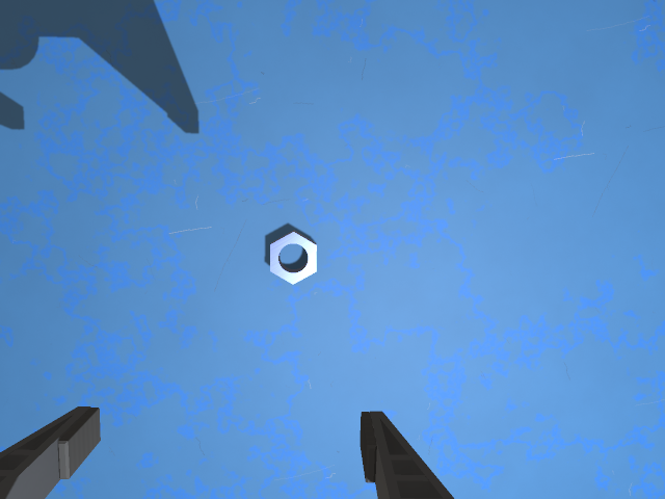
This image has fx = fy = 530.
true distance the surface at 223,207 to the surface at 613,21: 30.8 centimeters
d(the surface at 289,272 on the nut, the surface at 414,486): 27.1 centimeters
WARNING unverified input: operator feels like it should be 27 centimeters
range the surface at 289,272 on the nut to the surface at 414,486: 27.1 centimeters
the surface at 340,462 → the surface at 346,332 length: 10.1 centimeters
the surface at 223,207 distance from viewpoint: 37.6 centimeters
